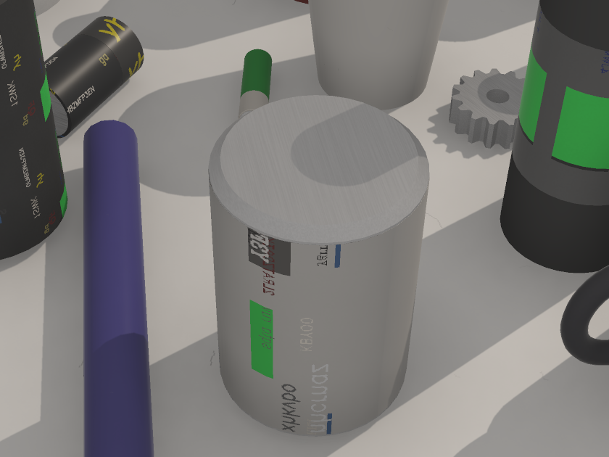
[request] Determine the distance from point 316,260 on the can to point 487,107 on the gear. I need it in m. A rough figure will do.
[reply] 0.22 metres
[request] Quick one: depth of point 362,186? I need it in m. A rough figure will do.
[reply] 0.38 metres
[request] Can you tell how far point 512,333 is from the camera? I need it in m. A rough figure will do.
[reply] 0.48 metres
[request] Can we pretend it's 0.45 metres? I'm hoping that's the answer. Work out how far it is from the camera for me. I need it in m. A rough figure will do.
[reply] 0.48 metres
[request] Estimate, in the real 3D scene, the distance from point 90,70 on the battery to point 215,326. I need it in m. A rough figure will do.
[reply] 0.15 metres
